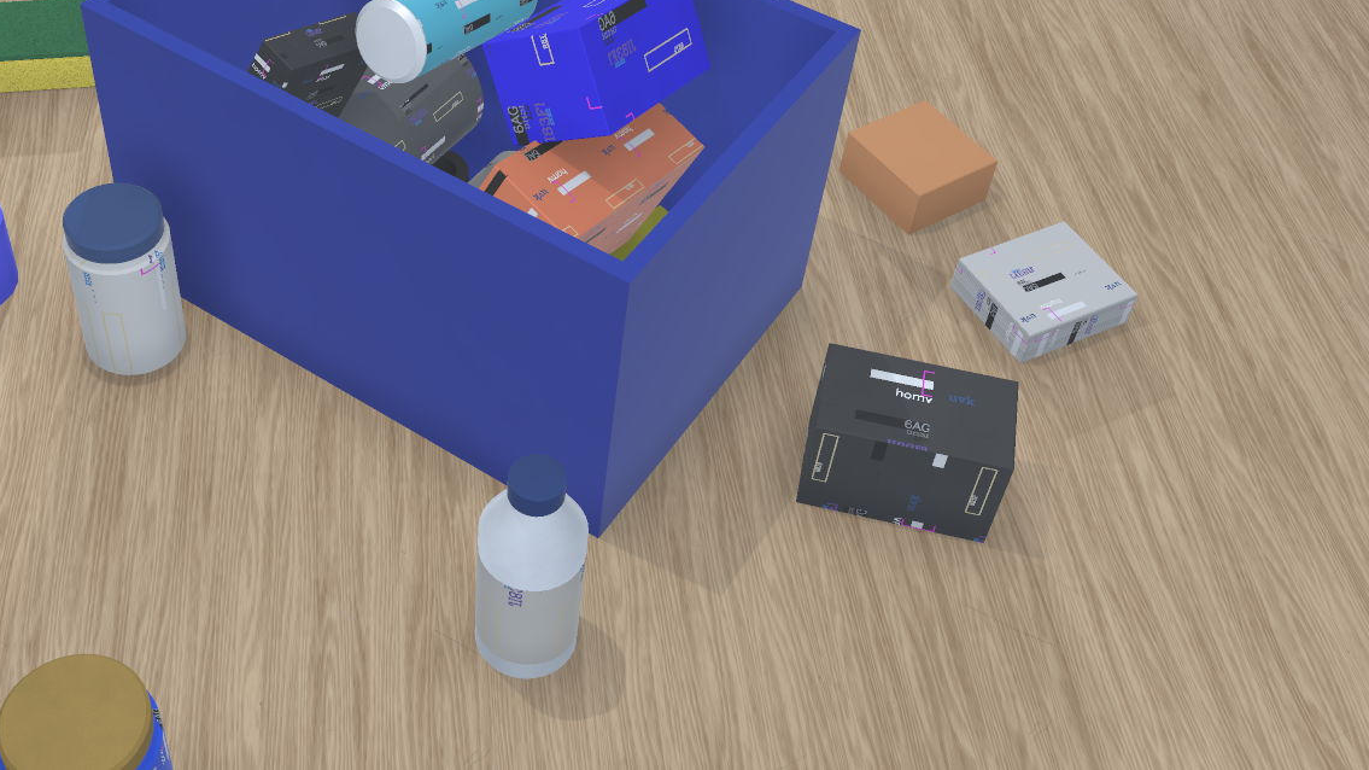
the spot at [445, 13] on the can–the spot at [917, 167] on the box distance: 37.6 cm
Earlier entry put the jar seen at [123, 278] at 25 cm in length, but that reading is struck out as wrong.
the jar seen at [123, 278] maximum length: 12.4 cm
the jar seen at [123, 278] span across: 6.2 cm
